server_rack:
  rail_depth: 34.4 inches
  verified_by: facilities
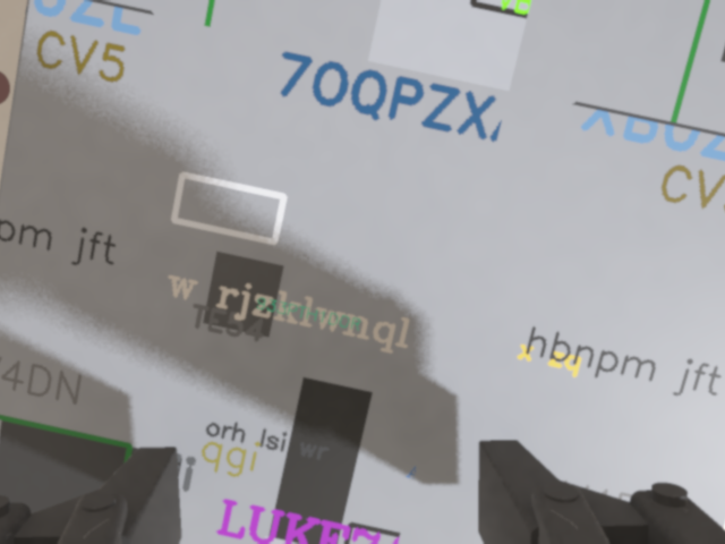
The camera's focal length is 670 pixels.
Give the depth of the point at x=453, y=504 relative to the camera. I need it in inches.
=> 5.2 inches
